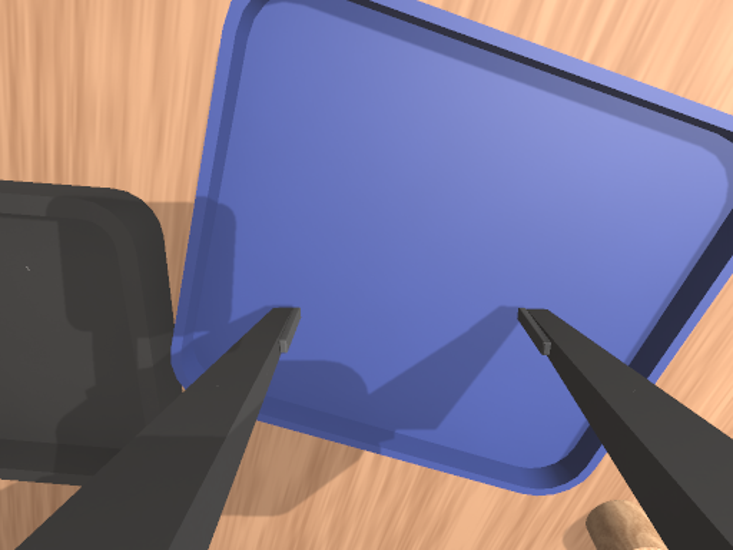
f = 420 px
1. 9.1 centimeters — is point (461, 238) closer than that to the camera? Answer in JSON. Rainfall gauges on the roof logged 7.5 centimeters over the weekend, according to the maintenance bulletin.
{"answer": false}
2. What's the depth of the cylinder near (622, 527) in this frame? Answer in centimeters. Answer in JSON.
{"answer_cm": 17.9}
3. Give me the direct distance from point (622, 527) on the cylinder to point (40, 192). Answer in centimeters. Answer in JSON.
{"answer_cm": 25.5}
